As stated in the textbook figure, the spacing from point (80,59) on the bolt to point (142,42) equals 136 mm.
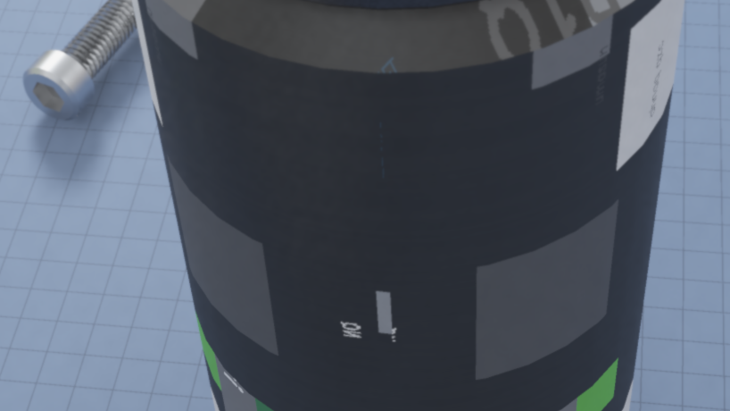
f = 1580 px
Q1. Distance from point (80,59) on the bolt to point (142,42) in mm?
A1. 136 mm

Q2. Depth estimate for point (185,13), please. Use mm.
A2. 161 mm

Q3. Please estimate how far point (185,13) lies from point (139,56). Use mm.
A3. 169 mm

